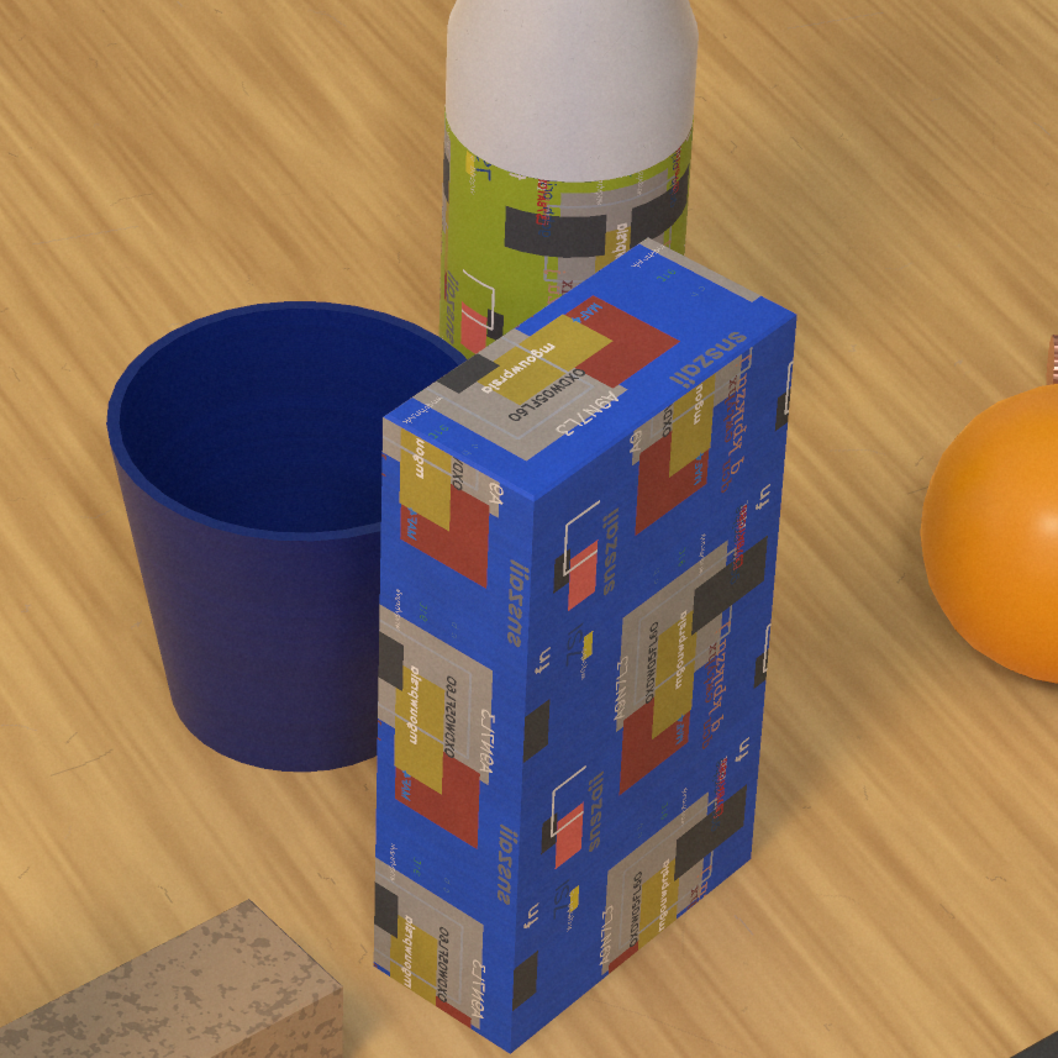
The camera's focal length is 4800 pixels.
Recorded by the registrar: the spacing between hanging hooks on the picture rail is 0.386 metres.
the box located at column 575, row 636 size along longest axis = 0.175 metres
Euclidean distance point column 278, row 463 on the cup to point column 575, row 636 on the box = 0.177 metres
